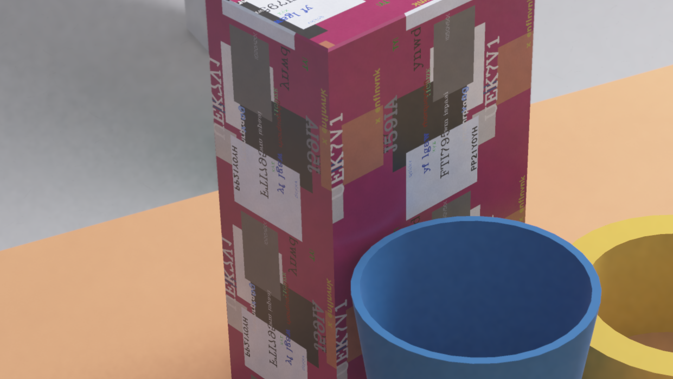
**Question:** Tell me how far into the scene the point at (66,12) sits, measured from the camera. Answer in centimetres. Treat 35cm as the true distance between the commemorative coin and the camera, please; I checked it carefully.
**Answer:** ~245.2cm

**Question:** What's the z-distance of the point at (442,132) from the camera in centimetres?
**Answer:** ~60.3cm

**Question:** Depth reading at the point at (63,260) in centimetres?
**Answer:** ~75.2cm

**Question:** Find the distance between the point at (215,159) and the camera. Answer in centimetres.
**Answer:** ~211.4cm

